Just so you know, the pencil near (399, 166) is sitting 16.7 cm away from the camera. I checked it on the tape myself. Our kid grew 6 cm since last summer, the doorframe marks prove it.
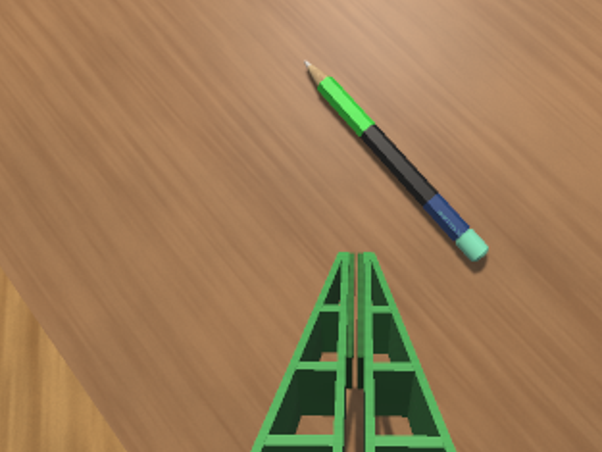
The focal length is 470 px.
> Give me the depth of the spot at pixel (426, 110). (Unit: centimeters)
17.4
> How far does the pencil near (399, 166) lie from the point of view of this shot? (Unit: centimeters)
16.7
